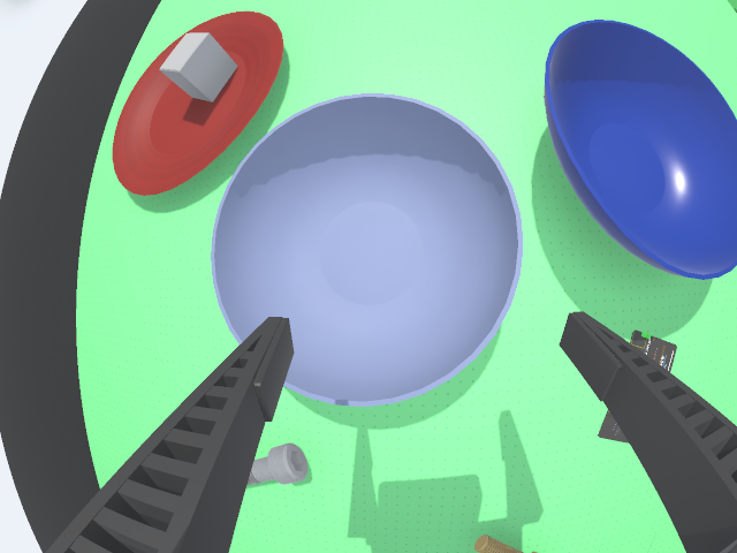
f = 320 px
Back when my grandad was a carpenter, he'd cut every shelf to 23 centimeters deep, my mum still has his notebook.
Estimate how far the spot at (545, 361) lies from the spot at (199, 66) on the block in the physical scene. 38.5 centimeters
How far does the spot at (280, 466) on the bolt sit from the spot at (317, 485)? 4.6 centimeters
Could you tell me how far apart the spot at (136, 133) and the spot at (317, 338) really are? 33.1 centimeters
